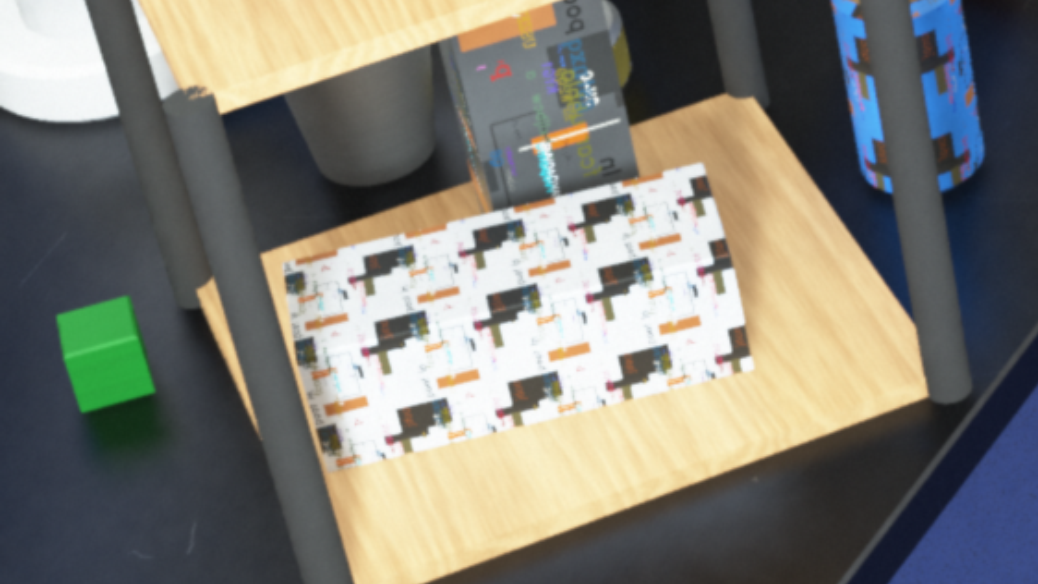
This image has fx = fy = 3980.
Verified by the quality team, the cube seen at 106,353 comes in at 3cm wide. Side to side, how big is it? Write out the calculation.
True size ≈ 3.0 cm, as given
No estimate is needed, so the answer is 3.0 cm.
